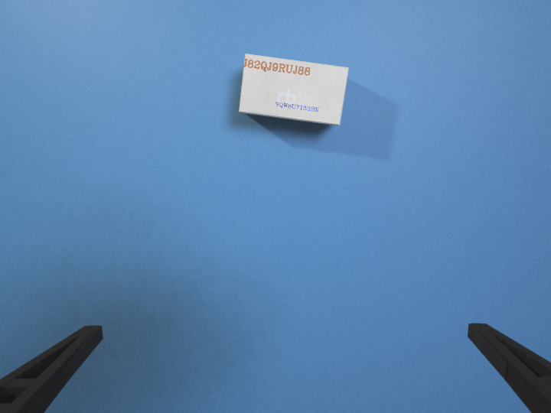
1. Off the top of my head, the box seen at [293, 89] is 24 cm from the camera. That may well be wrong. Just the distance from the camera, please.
30.7 cm
